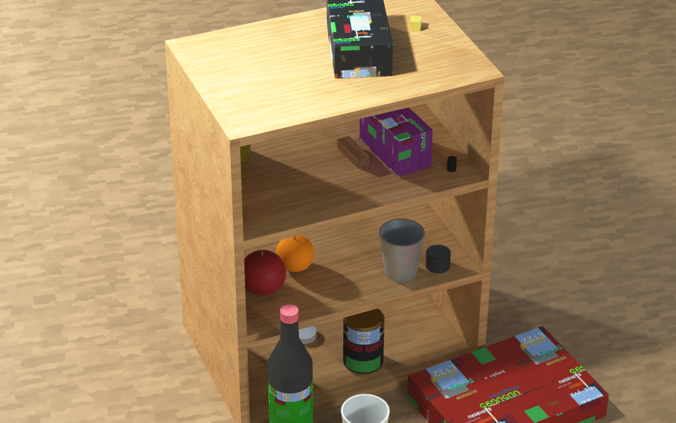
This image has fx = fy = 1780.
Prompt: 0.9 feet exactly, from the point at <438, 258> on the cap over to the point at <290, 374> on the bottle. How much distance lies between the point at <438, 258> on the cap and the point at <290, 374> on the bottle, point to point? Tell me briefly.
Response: The stated value is 0.9 feet.

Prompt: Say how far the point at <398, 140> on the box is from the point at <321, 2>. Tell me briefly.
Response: 3.6 feet

